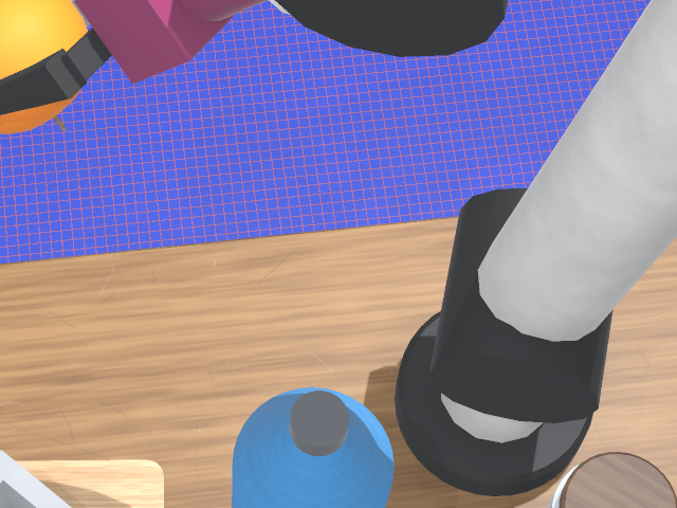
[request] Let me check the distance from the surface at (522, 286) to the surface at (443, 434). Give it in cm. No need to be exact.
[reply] Approximately 24 cm
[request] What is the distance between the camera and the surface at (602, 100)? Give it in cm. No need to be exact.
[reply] Approximately 92 cm
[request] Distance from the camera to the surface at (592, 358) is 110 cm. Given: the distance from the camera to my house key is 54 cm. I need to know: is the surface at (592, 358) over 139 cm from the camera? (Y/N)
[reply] N
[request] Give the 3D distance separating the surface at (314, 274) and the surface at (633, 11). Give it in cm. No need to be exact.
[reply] Approximately 94 cm
